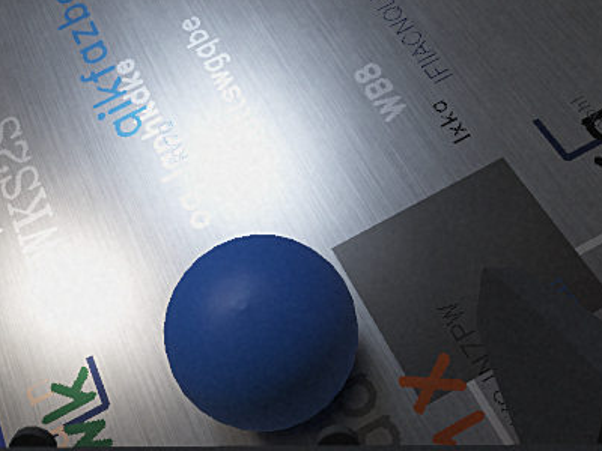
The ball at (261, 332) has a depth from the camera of 0.19 m.
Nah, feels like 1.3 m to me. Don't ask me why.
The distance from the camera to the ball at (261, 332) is 0.19 m.
